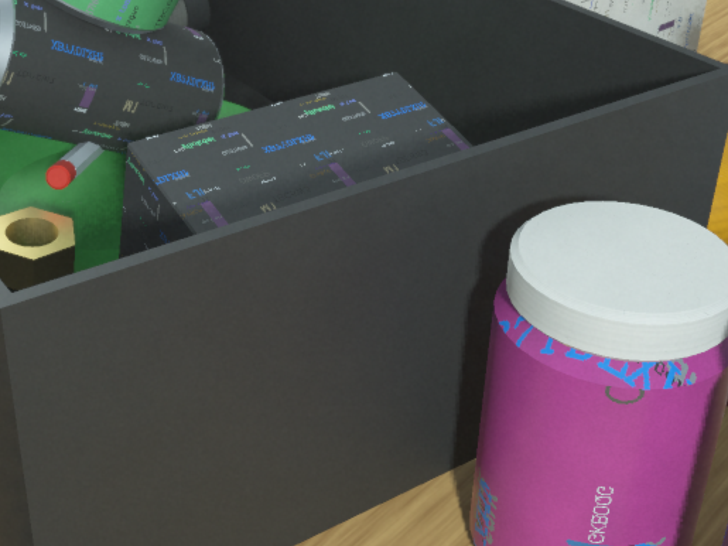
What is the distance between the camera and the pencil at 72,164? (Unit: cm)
47.9 cm
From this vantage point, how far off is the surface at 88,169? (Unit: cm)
56.5 cm
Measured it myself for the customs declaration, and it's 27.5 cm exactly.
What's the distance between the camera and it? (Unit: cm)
27.5 cm
